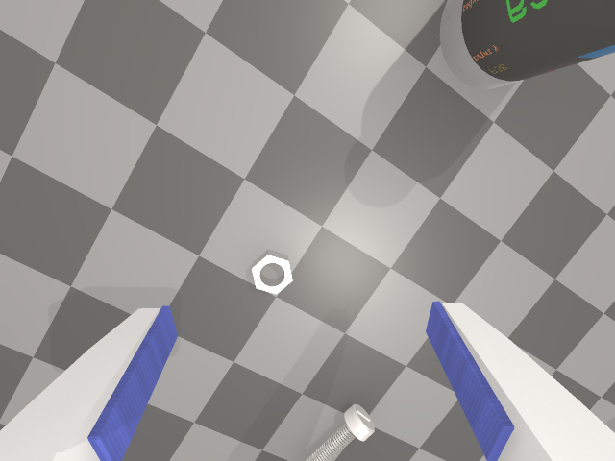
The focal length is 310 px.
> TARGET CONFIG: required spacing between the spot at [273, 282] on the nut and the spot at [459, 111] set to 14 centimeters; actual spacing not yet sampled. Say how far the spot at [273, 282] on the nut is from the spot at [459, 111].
roughly 11 centimeters
